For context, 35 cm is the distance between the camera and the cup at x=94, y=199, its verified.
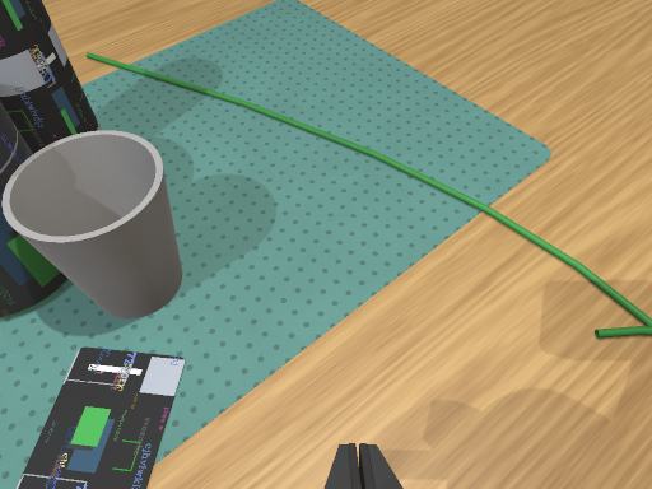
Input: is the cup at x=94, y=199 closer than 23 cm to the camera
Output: no
